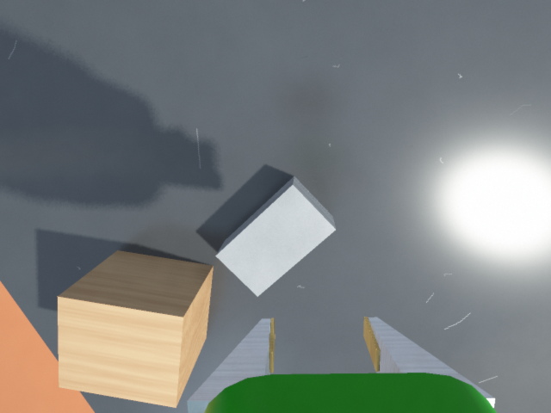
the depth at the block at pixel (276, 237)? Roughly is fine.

The distance between the lens and the block at pixel (276, 237) is 21 cm.

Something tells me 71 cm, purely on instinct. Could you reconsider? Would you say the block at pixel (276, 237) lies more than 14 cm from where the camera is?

yes

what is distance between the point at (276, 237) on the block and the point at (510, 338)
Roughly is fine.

The point at (276, 237) on the block and the point at (510, 338) are 16 cm apart.

